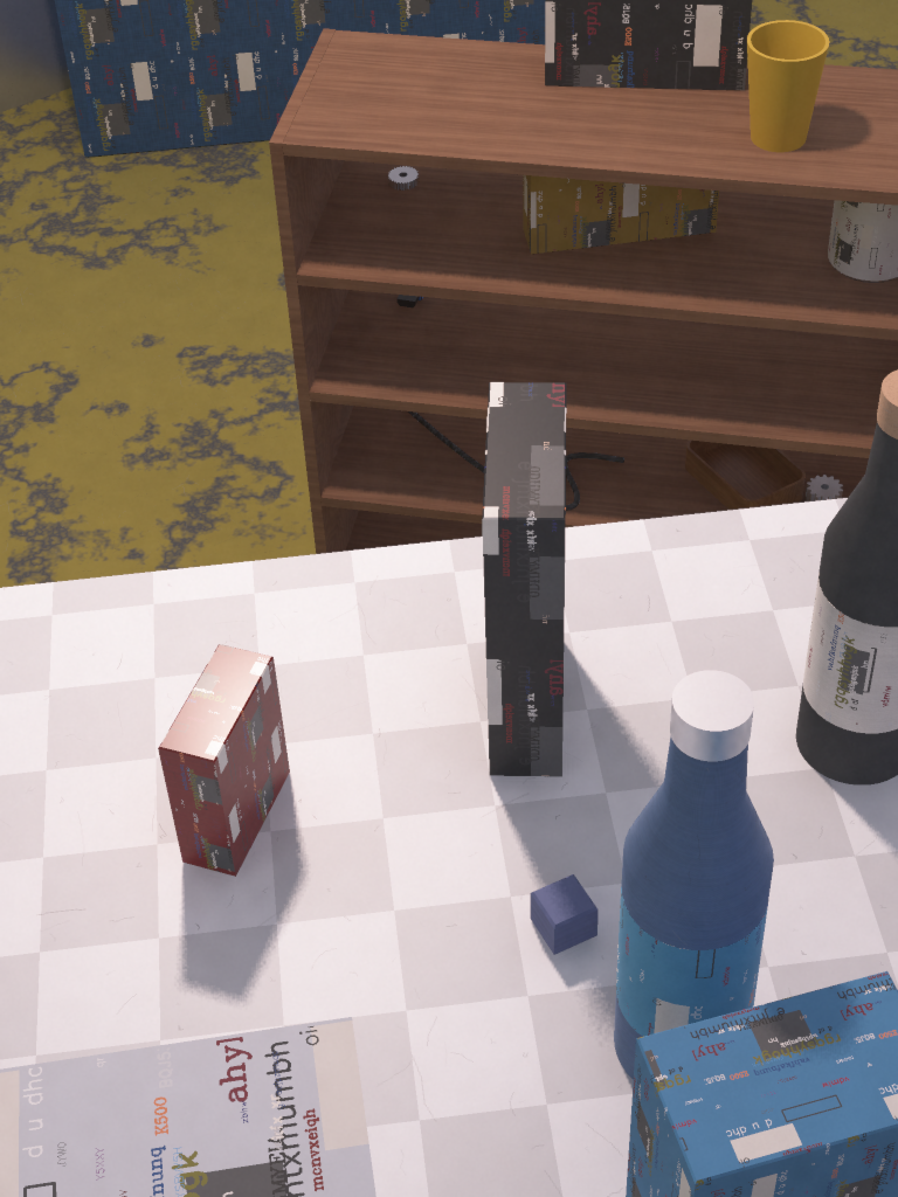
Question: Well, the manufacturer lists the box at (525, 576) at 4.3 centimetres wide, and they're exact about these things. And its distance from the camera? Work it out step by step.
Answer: True size = 4.3 cm, as given
Edges: (484, 579), (564, 579)
Size in the image = 564 - 484 = 80 px
Focal length ≈ 1930 px
Distance = focal length × true size / size in the image = 1930 × 4.3 / 80 = 103.7 cm
